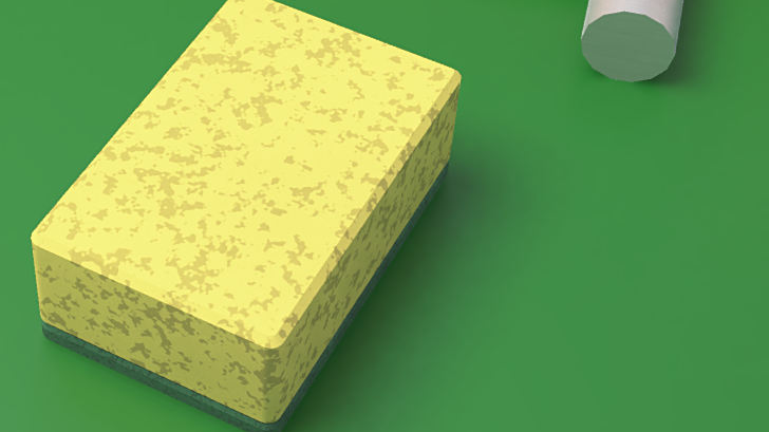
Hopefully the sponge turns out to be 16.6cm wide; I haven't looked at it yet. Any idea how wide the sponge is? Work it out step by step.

Depth ≈ 45.3 cm
Edge pixels: (125, 122), (375, 284)
Span in pixels = √((375 - 125)² + (284 - 122)²) = 298 px
Focal length ≈ 1770 px
True span = depth × span in pixels / focal length = 45.3 × 298 / 1770 = 7.6 cm
